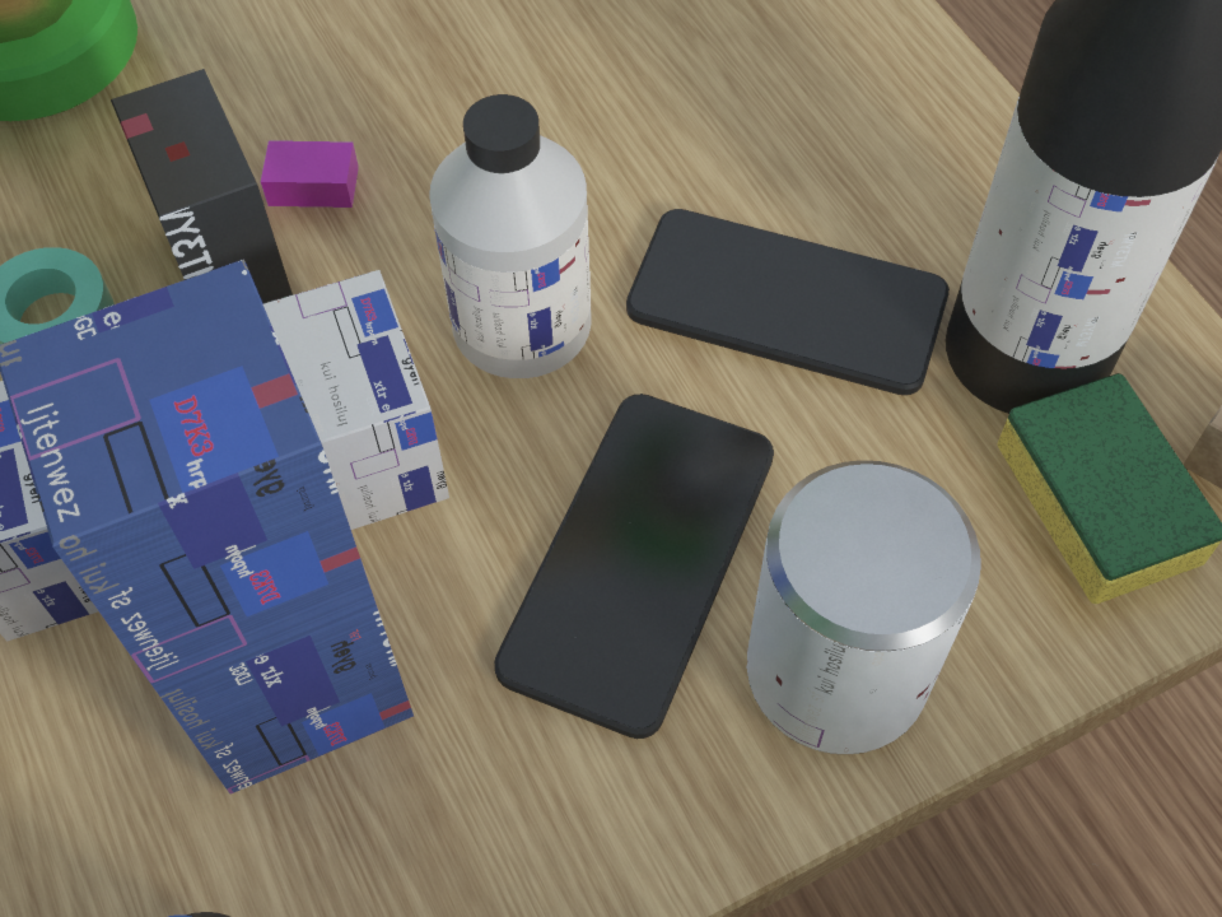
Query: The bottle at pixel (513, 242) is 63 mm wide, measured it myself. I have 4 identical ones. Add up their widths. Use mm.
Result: 252 mm
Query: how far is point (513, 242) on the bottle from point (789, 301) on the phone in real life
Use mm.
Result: 153 mm
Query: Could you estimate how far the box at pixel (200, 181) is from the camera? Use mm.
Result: 631 mm
